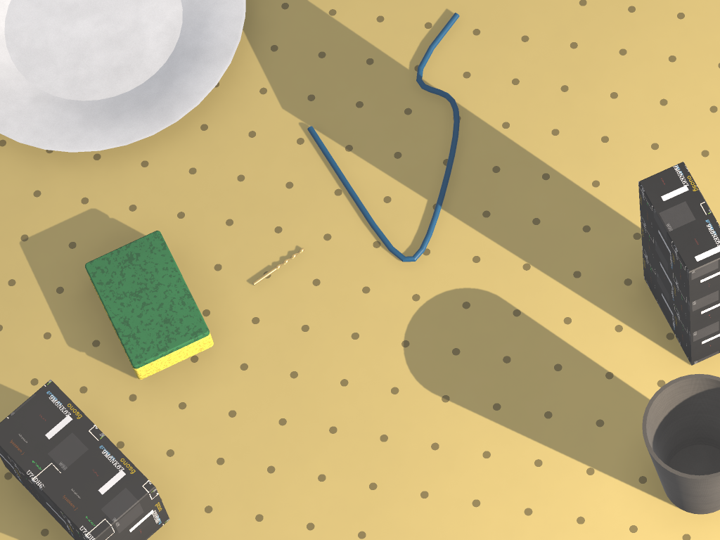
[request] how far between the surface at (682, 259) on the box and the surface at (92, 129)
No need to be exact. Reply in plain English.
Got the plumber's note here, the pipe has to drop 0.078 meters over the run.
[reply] roughly 0.6 meters
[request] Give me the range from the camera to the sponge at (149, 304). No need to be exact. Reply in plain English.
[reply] Approximately 2.6 meters.
